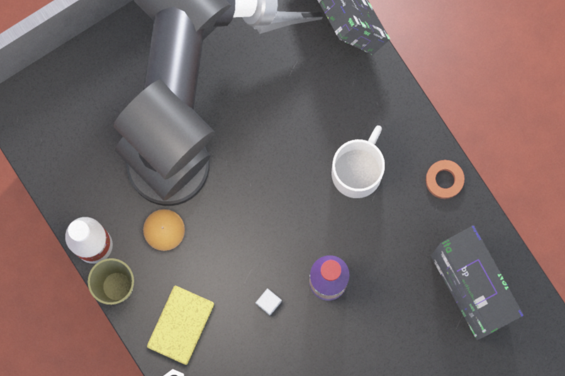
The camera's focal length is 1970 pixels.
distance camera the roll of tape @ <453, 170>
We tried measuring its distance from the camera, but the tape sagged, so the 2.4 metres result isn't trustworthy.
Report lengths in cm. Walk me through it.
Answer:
Actual span ≈ 6.0 cm
Edge pixels: (426, 179), (464, 179)
Span in the image = 464 - 426 = 38 px
Depth = focal length · actual span / span in the image = 1970 · 6.0 / 38 = 311.1 cm
